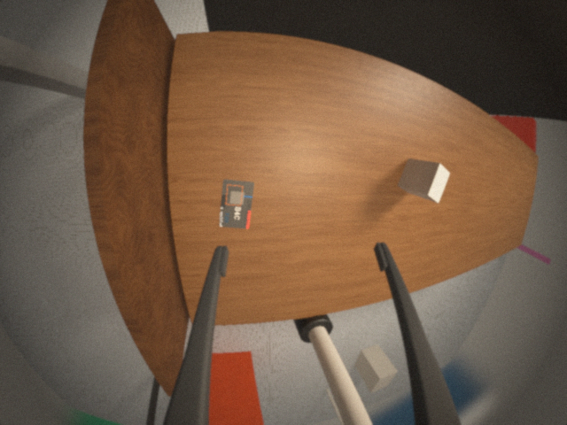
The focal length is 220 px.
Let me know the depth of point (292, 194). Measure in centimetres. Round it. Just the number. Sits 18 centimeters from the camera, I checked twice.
18

